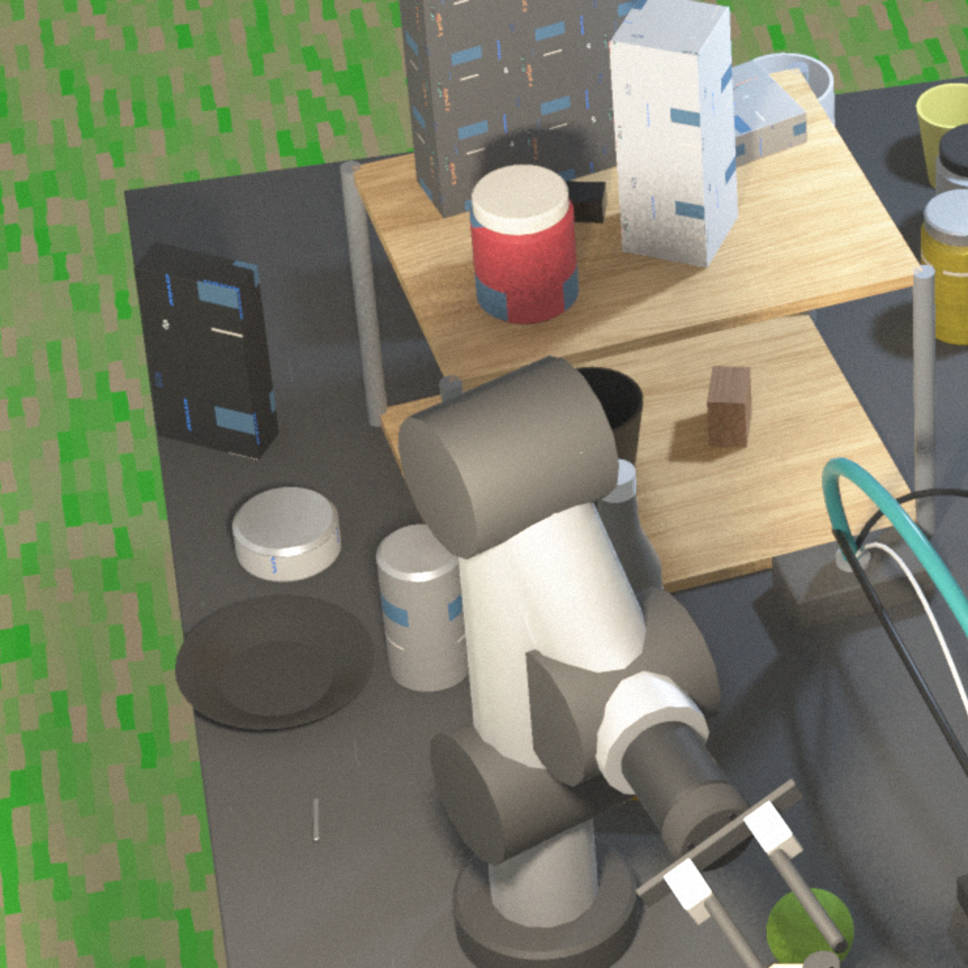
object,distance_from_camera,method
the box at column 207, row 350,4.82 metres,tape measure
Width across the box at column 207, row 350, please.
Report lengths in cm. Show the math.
Distance from the camera = 482.0 cm (your figure)
Edge pixels: (147, 358), (267, 343)
Span in the image = √((267 − 147)² + (358 − 343)²) = 121 px
Focal length ≈ 4540 px
True span = distance from the camera × span in the image / focal length = 482.0 × 121 / 4540 = 12.8 cm
